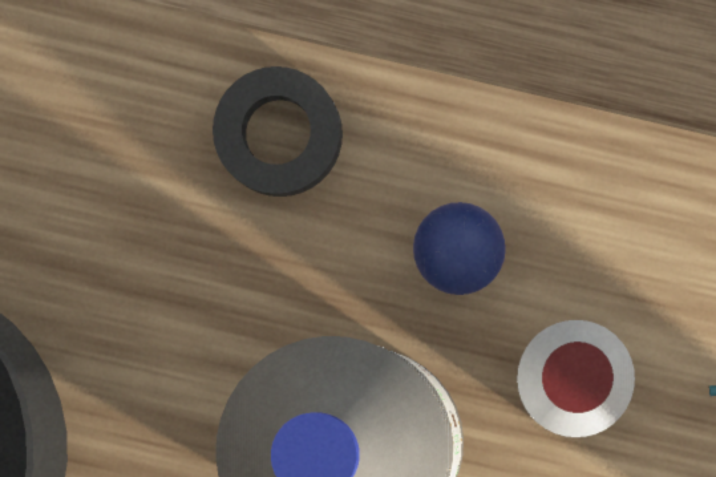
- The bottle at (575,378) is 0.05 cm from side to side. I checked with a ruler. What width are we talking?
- That 0.05 cm doesn't fit this picture. I'd estimate 0.05 metres.
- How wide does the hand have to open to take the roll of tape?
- roughly 0.06 metres
